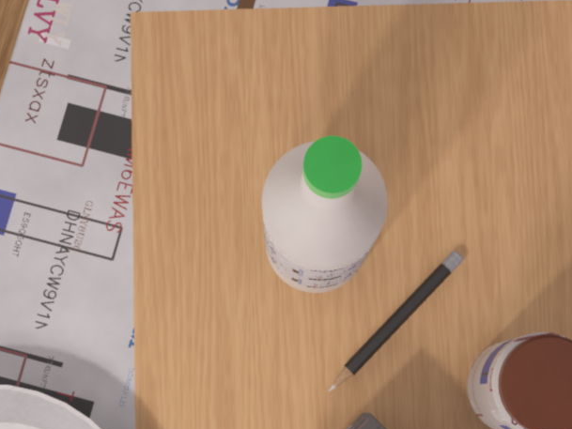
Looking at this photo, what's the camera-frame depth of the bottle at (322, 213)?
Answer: Around 67.8 centimetres.
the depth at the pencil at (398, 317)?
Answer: Around 89.8 centimetres.
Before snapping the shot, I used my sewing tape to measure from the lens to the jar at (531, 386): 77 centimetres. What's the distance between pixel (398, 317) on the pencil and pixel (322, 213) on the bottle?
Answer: Around 24.2 centimetres.
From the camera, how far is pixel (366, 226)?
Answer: Around 71.2 centimetres.
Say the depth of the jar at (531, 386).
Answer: 77 centimetres.
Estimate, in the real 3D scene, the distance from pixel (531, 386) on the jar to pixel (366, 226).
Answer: Around 15.9 centimetres.
